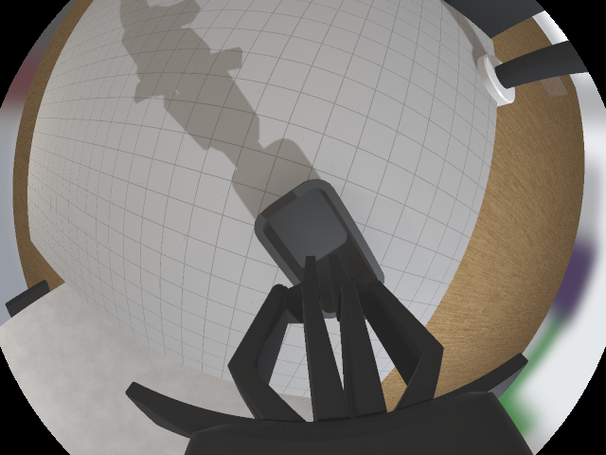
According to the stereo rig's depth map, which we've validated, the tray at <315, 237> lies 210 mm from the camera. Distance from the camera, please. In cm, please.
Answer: 21
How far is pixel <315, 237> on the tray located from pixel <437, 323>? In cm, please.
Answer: 139.2
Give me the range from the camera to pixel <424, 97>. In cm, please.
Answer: 17.9
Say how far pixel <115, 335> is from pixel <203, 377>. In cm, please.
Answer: 31.5
